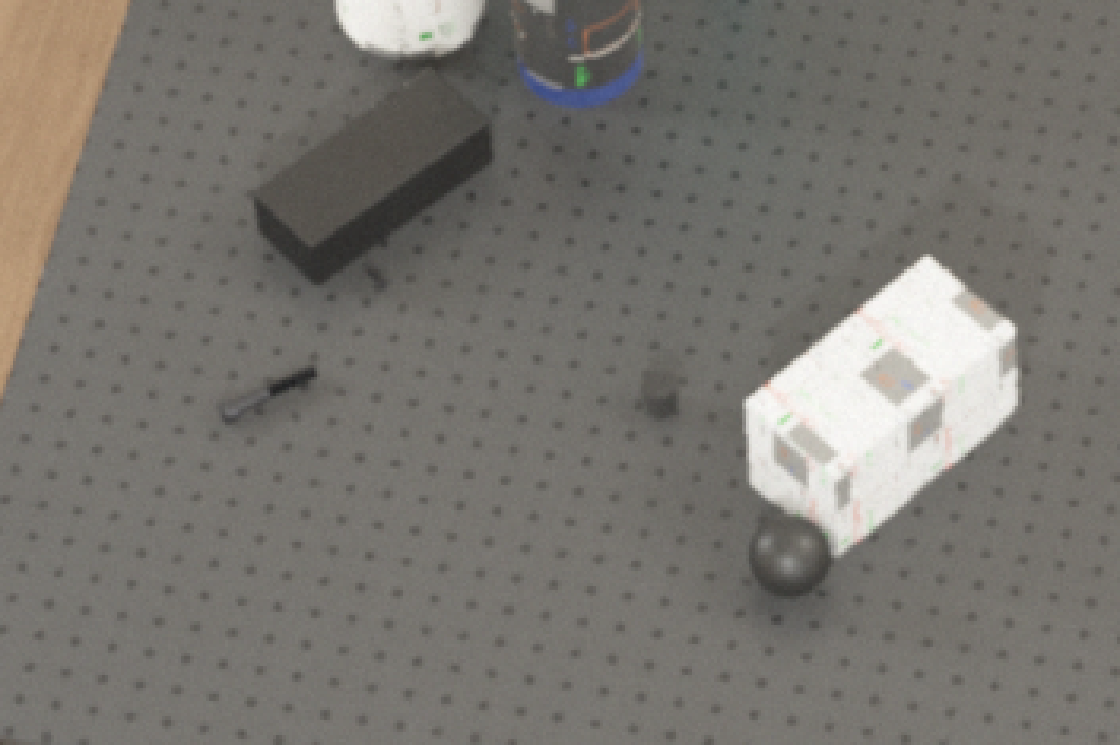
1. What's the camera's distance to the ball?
3.66 metres
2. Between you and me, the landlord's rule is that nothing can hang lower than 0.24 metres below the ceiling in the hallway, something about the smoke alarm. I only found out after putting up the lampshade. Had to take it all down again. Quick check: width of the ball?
0.04 metres
